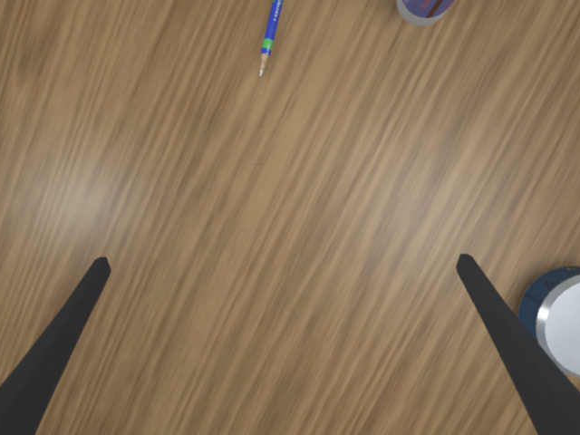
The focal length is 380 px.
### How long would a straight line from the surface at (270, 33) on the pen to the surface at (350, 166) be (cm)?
13.1 cm

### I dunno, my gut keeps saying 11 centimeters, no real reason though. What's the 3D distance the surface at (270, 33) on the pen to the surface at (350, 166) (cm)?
13.1 cm

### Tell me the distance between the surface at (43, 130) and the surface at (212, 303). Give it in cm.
22.4 cm

